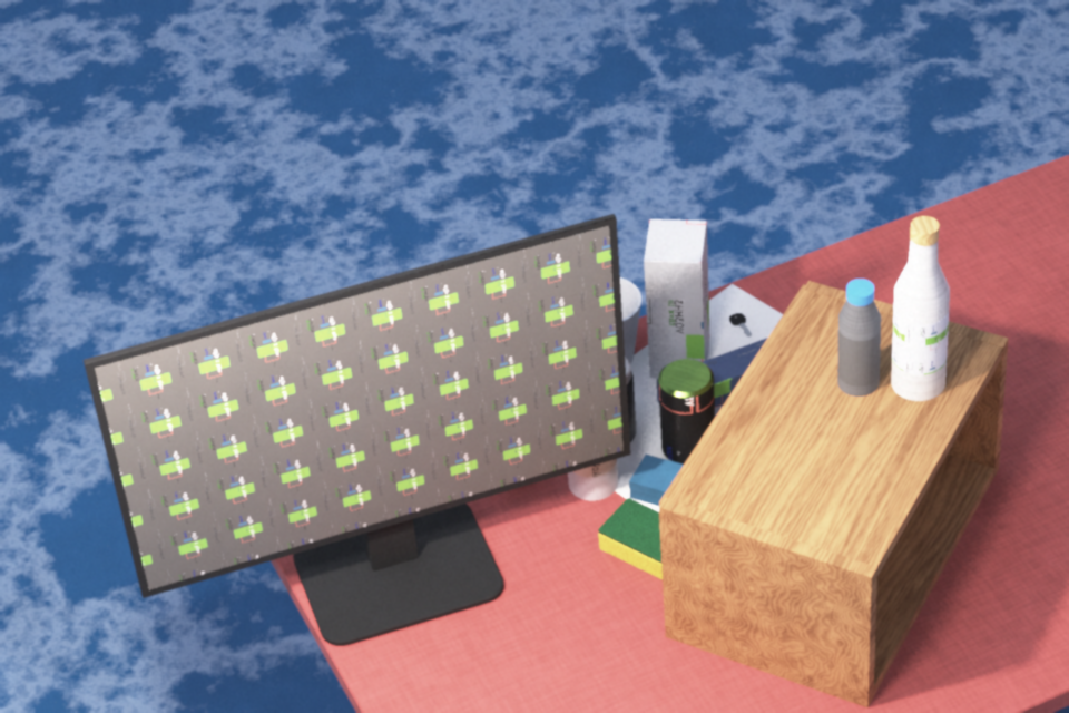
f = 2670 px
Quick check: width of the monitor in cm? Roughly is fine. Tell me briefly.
The monitor: about 58 centimeters.
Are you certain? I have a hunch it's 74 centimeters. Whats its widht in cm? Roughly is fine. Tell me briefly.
Looks like 58 centimeters.
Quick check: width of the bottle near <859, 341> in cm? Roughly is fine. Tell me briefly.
About 4 centimeters.
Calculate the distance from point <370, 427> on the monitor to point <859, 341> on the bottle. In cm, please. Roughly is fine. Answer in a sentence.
I'd say 55 centimeters.
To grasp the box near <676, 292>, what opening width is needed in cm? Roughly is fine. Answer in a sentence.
It's about 8 centimeters across.
